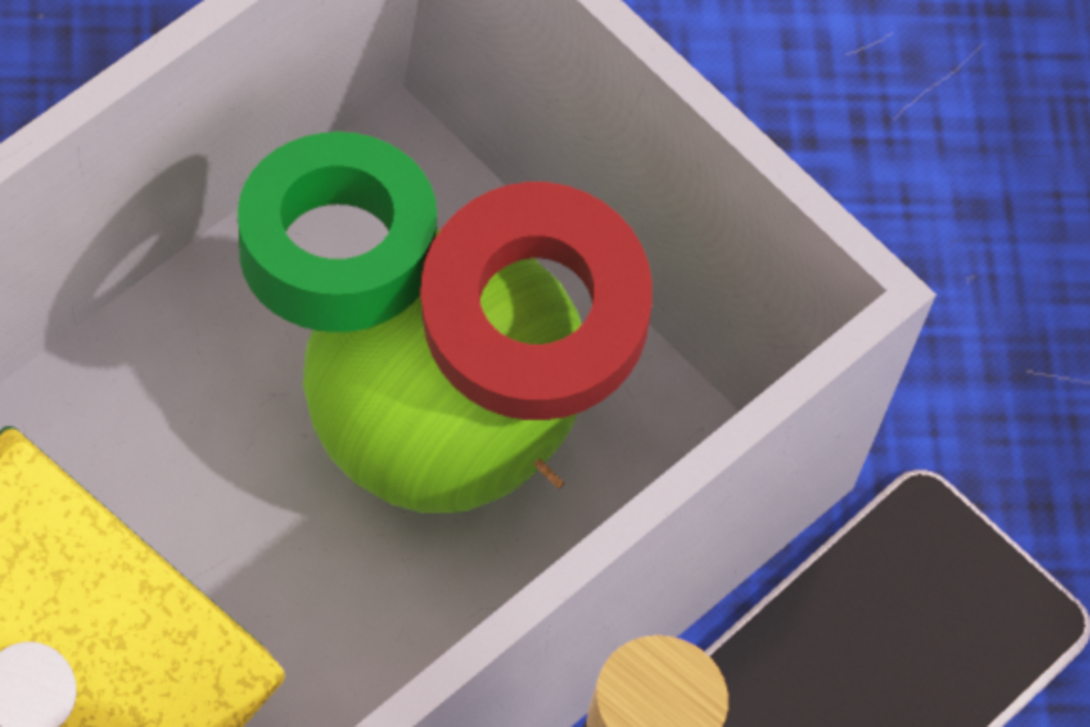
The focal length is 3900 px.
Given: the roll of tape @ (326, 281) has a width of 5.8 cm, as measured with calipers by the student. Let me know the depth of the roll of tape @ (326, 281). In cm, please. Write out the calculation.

True size ~ 5.8 cm (from the question)
Opposite edges: (239, 232), (436, 232)
Apparent size = 436 - 239 = 197 px
Depth = focal length * true size / apparent size = 3900 * 5.8 / 197 = 114.8 cm
